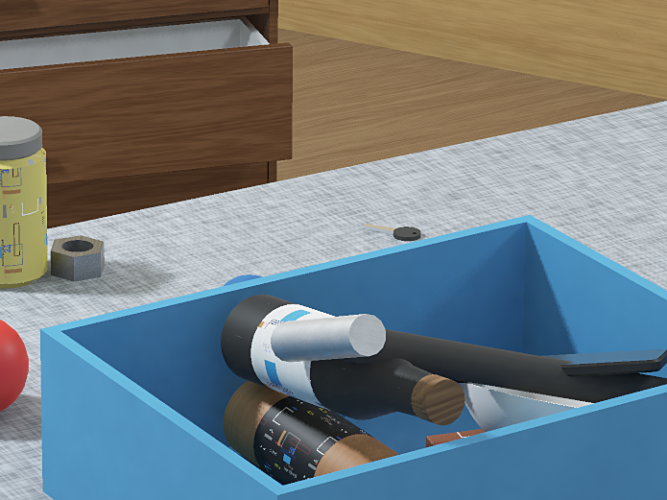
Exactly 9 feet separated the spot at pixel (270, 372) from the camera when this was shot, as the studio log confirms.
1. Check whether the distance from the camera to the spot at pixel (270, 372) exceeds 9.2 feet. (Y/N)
N
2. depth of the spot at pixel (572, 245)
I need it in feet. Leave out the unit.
9.5
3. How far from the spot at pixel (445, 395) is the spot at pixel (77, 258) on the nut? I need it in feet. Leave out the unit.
1.9
